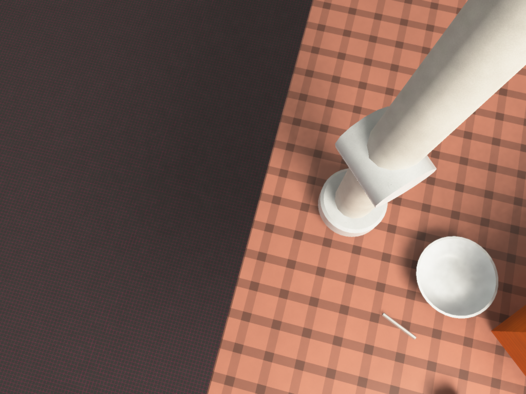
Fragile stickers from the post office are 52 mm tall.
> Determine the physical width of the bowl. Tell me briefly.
101 mm
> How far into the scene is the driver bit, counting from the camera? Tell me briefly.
Its depth is about 595 mm.
